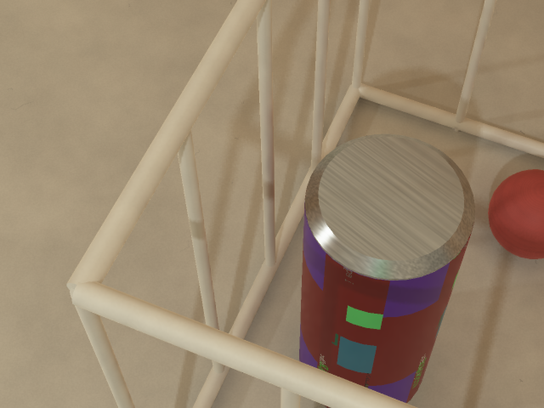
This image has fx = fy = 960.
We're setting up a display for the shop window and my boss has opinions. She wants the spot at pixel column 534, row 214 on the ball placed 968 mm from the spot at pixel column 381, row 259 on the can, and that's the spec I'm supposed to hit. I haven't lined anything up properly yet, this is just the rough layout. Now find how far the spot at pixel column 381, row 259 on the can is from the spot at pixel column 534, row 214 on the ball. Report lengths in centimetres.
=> 14.5 cm.
